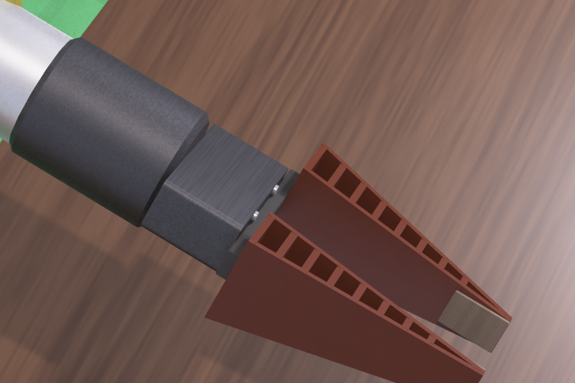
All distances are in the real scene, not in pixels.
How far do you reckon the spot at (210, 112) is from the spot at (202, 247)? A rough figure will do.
0.3 m
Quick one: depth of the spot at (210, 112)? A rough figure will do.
1.7 m
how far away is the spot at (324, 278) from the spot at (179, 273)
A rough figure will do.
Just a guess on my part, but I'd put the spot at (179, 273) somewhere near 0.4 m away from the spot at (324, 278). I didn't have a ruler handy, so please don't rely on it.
0.2 m
